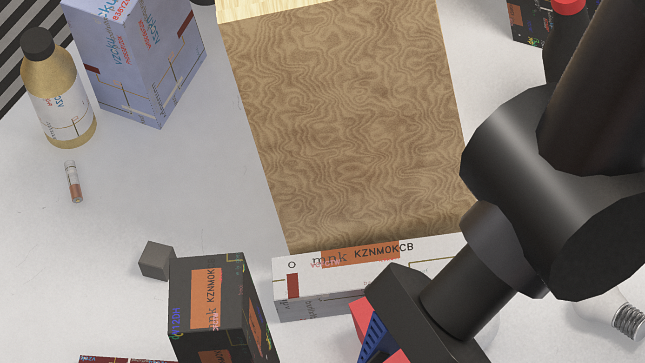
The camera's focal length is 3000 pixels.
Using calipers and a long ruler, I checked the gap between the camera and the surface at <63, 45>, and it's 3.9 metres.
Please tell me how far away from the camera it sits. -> 3.9 metres.
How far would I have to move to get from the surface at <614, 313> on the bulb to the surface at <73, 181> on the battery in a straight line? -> 0.54 metres.
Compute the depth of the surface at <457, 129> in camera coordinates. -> 2.59 metres.
